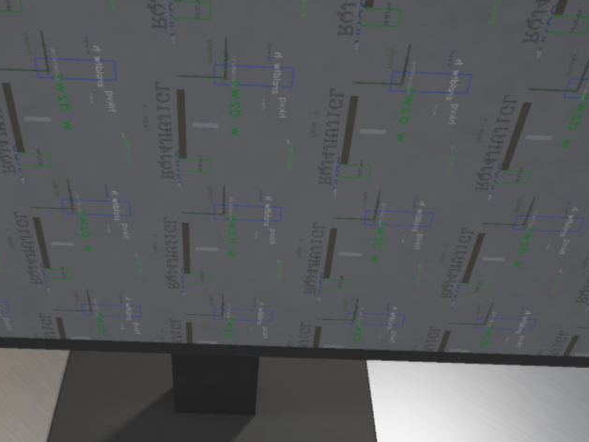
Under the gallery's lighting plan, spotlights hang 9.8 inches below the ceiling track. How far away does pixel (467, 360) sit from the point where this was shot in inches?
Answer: 16.7
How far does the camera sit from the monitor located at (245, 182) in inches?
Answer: 13.1
